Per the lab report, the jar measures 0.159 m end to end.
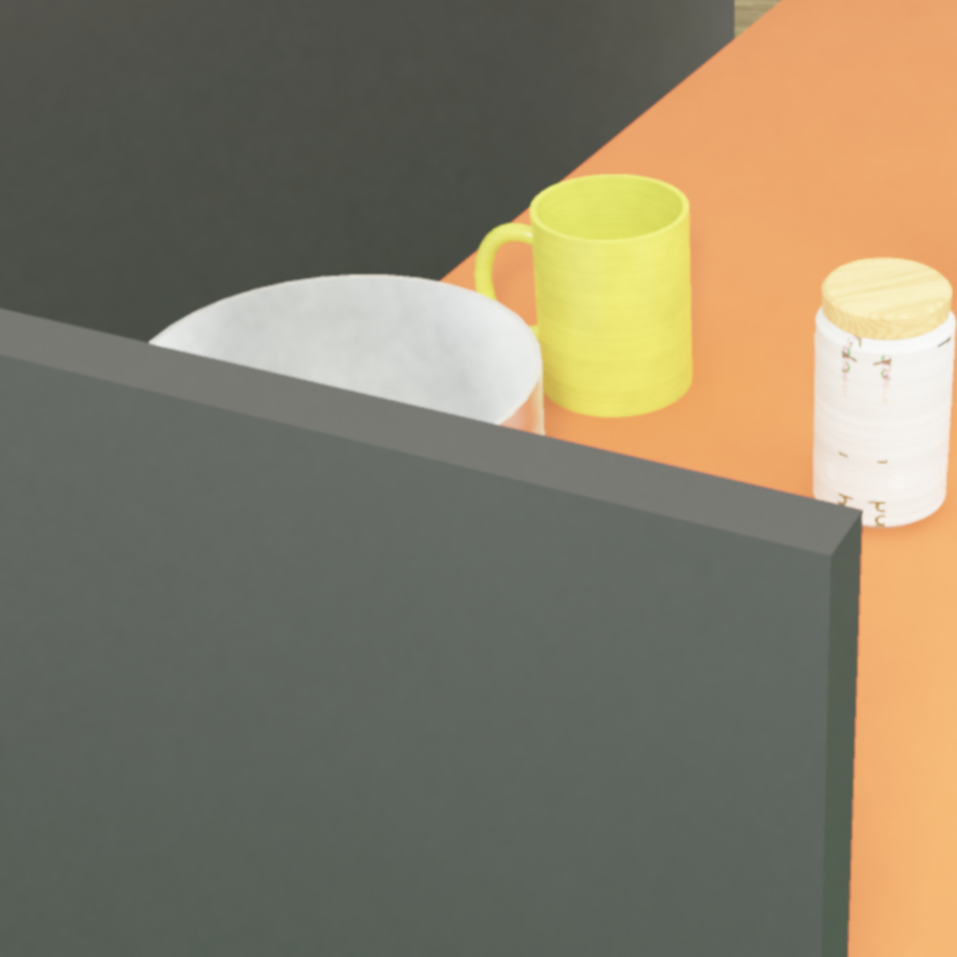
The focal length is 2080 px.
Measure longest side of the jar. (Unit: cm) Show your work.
Physical span = 15.9 cm (as stated)
No estimate is needed, so the answer is 15.9 cm.
